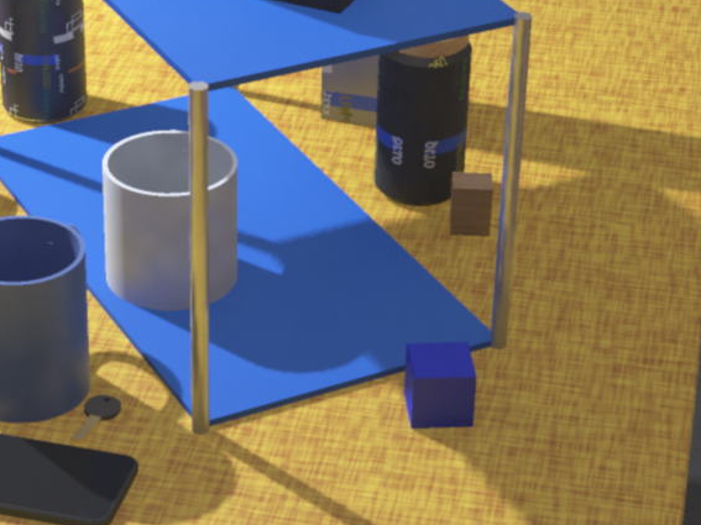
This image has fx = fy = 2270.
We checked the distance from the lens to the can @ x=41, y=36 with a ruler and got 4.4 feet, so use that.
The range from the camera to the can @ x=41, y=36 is 4.4 feet.
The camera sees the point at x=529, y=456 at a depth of 3.6 feet.
